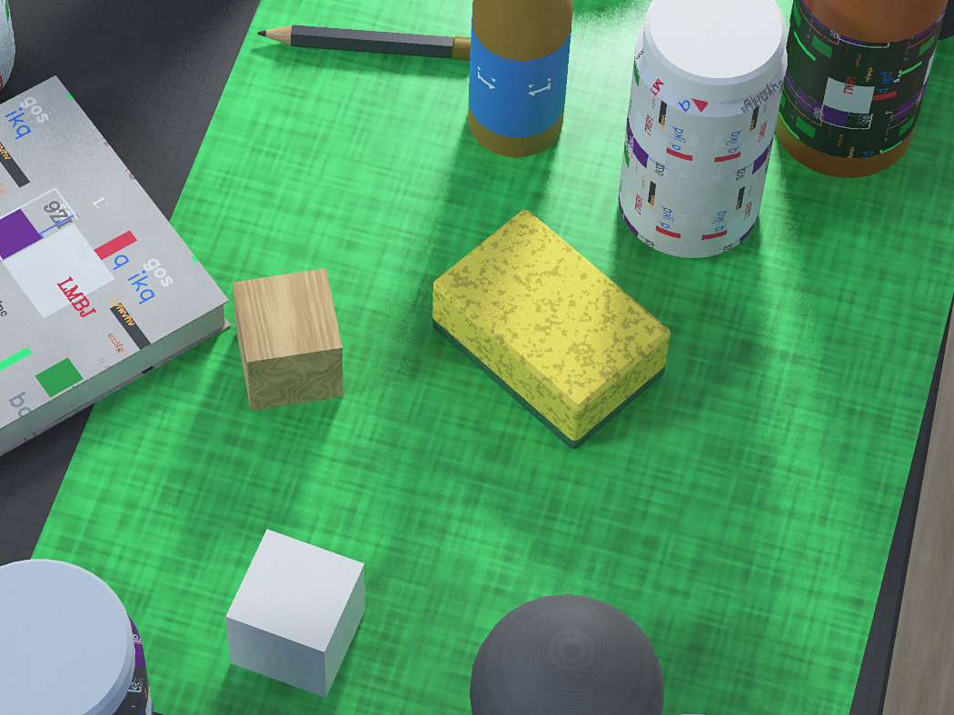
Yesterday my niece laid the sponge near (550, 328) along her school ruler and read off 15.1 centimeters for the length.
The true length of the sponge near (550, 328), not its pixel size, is 15.1 centimeters.
